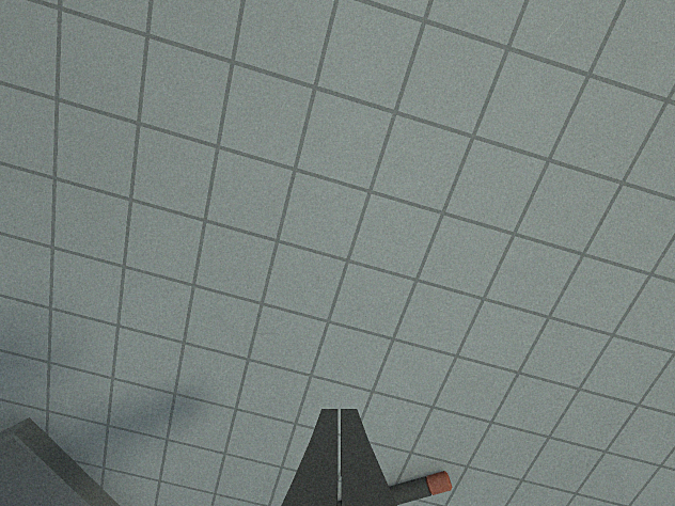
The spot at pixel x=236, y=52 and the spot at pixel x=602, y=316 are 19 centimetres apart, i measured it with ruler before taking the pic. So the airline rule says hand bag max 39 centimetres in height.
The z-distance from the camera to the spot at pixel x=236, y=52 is 14 centimetres.
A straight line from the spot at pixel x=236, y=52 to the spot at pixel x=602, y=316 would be 19 centimetres long.
